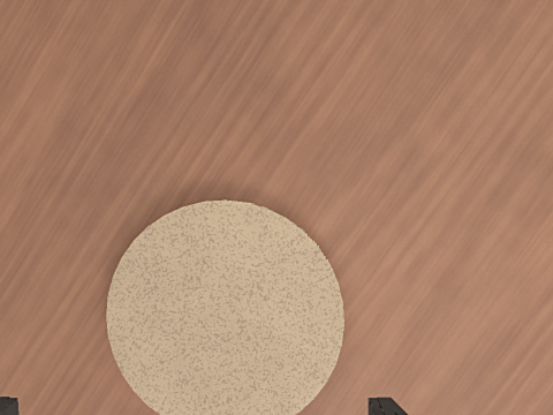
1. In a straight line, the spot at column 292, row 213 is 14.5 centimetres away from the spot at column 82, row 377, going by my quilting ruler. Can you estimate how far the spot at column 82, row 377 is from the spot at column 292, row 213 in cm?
14.5
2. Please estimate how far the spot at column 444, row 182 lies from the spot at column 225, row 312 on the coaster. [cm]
13
